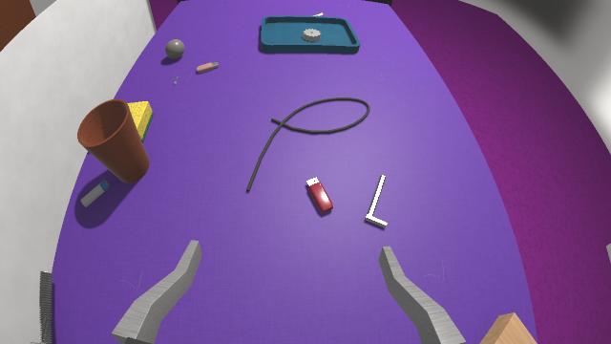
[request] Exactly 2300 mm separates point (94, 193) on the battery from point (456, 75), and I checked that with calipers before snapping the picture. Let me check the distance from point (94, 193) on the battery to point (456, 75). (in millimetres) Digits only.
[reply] 2300
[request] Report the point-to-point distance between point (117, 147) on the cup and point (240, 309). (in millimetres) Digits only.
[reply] 197
